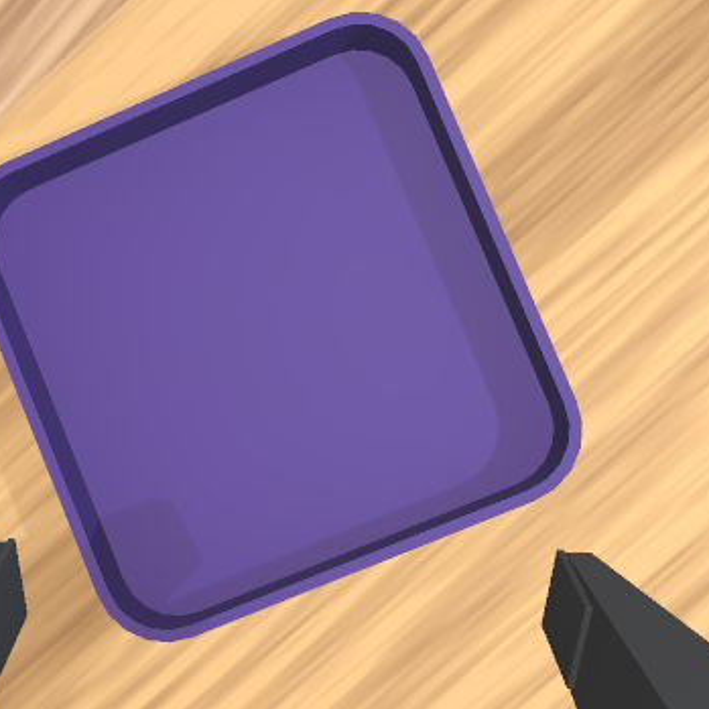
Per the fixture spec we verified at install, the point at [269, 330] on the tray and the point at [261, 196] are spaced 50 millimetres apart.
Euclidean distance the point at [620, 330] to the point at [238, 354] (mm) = 140
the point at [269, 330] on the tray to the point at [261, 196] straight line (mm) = 50
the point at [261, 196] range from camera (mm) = 292
